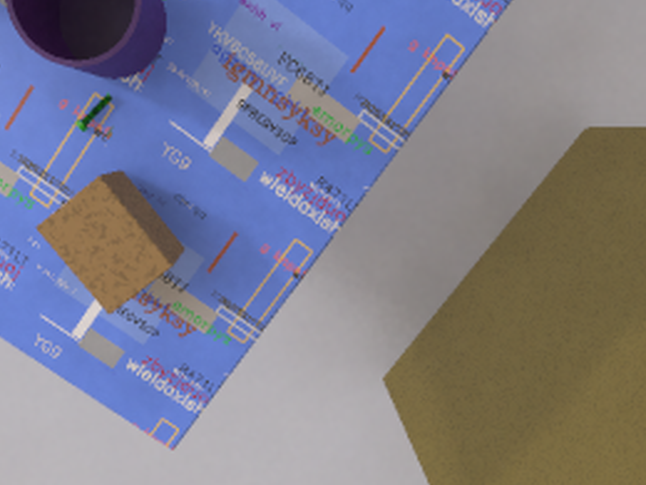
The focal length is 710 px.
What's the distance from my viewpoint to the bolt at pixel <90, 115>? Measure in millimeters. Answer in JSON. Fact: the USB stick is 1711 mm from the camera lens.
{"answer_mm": 444}
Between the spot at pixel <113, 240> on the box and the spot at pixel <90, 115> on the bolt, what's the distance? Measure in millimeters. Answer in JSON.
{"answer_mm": 94}
